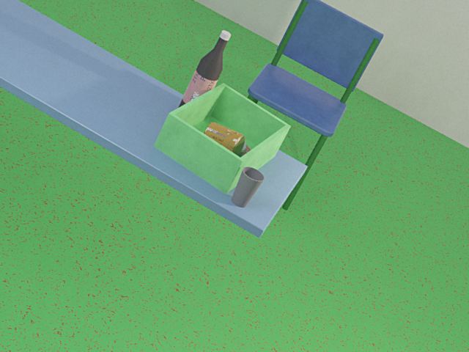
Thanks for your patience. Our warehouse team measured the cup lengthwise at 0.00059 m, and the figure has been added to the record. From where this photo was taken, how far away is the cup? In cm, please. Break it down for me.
0.00059 m can't be right, so I'll go by the picture.
True size ≈ 11.8 cm
Edges: (233, 203), (256, 169)
Apparent size = √((256 − 233)² + (203 − 169)²) = 41 px
Focal length ≈ 1090 px
Depth = focal length × true size ÷ apparent size = 1090 × 11.8 ÷ 41 = 313.7 cm
